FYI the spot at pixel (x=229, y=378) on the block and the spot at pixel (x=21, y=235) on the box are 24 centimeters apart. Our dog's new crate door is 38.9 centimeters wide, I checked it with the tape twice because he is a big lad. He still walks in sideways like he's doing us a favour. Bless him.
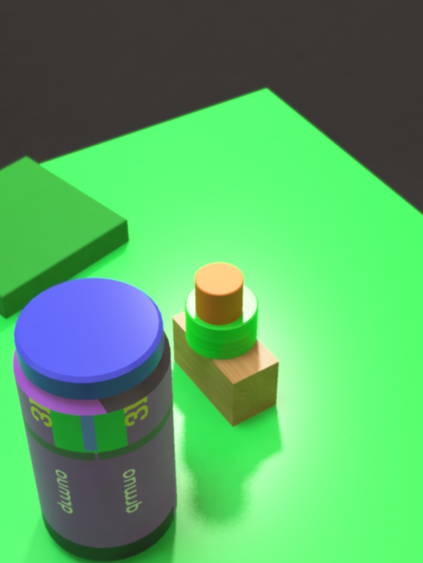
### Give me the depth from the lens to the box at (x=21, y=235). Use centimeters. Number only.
80.5

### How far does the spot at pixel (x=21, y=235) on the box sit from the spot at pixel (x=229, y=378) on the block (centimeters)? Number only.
24

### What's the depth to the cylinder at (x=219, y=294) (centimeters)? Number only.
63.8

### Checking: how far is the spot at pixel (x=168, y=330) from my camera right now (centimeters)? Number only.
75.9

